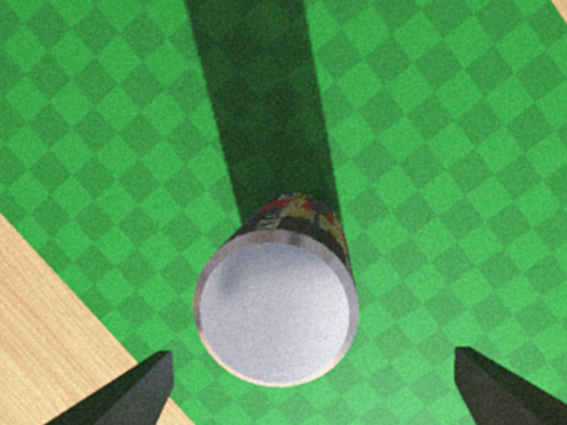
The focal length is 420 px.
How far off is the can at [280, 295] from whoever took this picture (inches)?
approx. 6.3 in
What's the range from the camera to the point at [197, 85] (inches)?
approx. 10.7 in
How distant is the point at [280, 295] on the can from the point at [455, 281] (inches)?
approx. 6.5 in
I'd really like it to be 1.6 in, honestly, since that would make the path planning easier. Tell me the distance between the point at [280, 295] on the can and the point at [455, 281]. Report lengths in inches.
approx. 6.5 in
